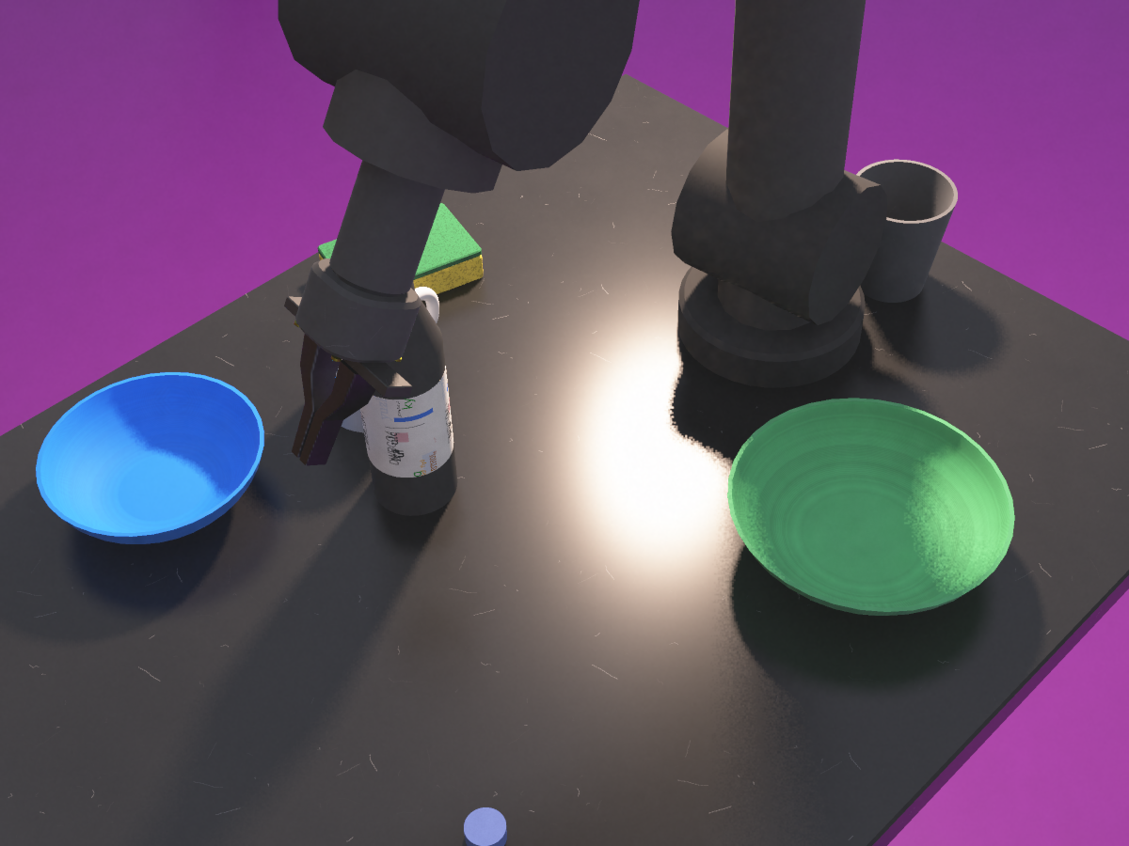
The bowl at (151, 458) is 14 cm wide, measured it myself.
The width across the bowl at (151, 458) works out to 14 cm.
